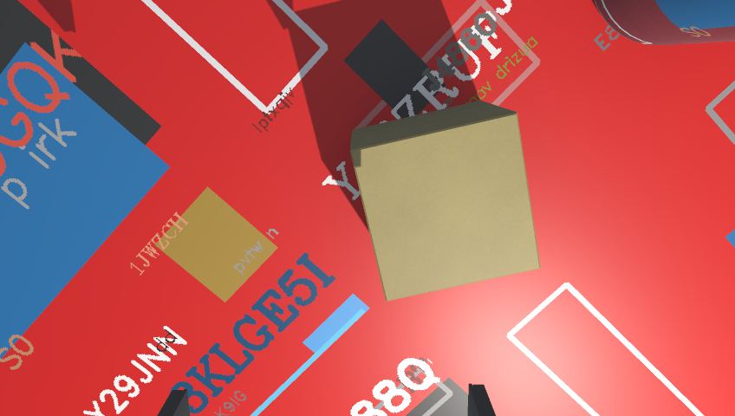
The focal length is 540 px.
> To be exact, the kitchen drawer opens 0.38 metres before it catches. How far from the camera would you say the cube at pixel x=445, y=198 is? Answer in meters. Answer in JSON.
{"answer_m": 0.2}
